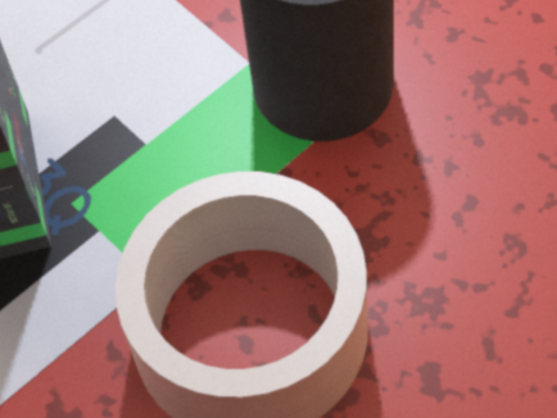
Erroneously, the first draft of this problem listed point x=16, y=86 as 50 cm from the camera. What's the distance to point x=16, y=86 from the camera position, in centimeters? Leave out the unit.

65.5

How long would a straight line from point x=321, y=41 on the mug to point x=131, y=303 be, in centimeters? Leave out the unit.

13

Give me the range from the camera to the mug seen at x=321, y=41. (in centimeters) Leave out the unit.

59.9

